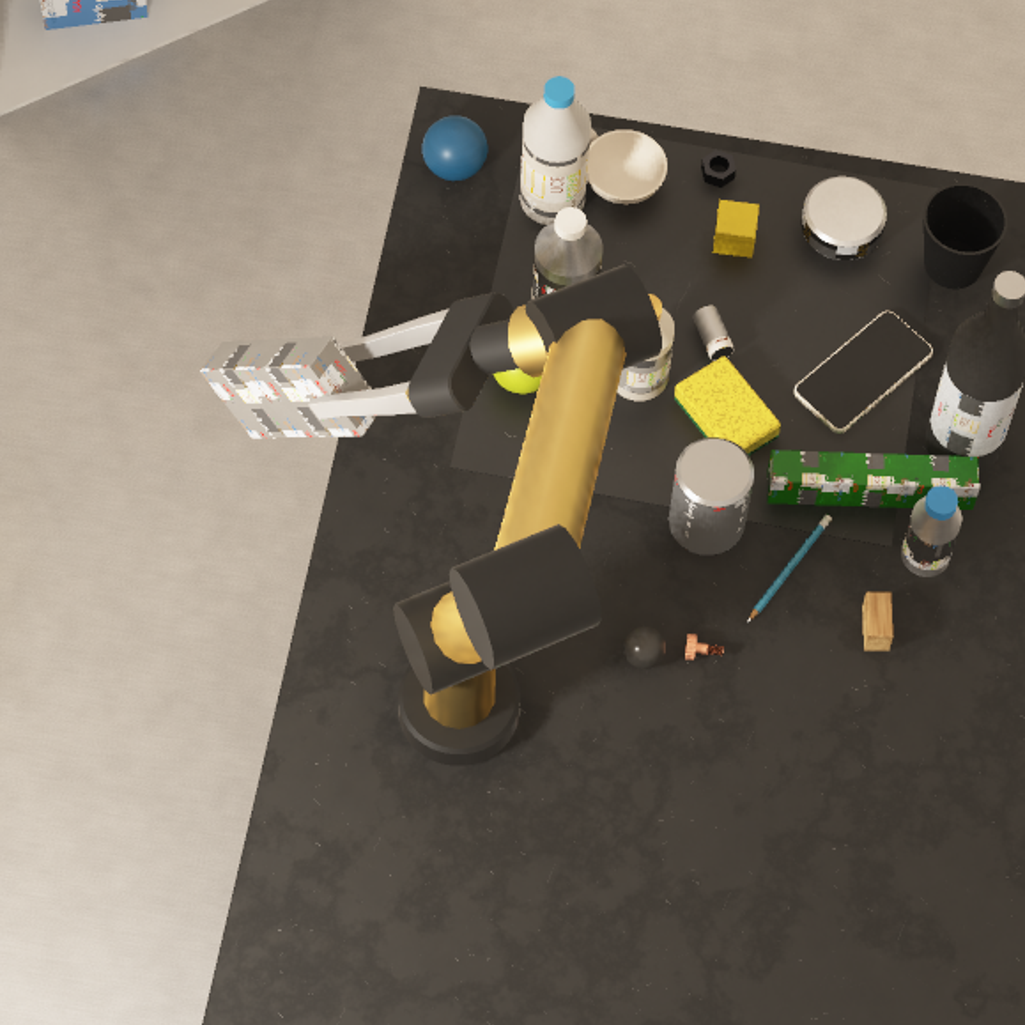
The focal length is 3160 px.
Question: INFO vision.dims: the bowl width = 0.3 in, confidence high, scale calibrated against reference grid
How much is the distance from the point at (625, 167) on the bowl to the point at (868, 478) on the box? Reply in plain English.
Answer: The distance is about 1.5 ft.

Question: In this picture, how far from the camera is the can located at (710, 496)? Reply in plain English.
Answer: 9.7 ft or so.

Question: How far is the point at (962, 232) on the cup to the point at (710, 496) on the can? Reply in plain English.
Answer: Just about 1.5 ft.

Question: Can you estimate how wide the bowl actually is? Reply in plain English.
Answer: That 0.3 in doesn't fit this picture. I'd estimate 0.3 ft.

